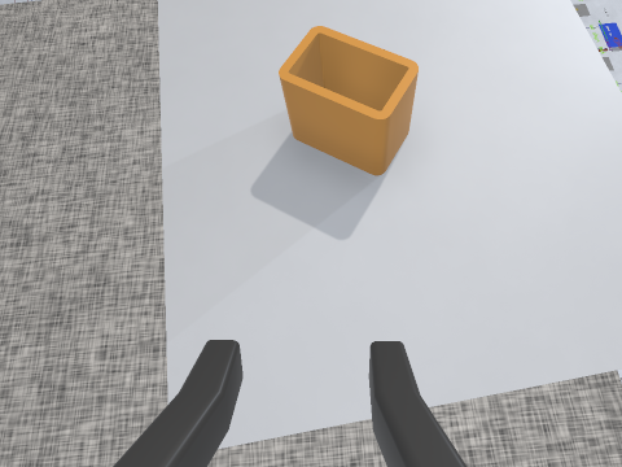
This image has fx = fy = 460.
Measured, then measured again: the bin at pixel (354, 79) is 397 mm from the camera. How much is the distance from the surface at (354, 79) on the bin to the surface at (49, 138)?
It comes to 298 mm.
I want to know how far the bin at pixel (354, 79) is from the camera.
The depth is 397 mm.
